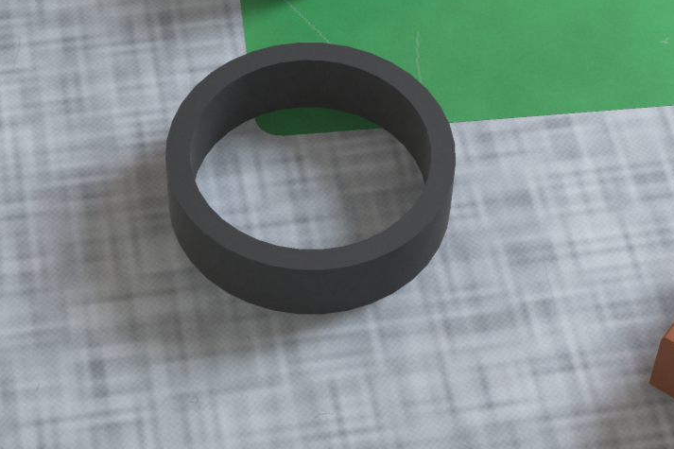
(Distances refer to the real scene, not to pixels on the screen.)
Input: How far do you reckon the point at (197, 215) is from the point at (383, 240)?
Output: 6 cm
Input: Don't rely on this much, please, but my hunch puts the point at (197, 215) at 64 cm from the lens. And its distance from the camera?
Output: 63 cm
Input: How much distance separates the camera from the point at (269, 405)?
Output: 62 cm
